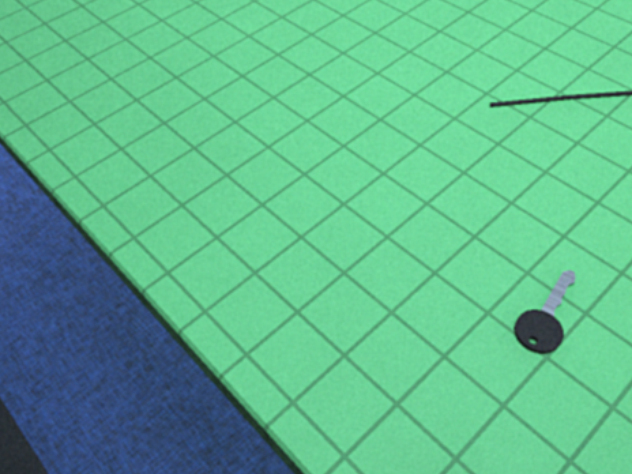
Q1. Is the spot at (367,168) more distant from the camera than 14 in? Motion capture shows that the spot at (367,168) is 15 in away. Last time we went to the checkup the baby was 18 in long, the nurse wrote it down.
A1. Yes

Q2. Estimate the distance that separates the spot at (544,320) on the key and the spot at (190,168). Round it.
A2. About 9 in

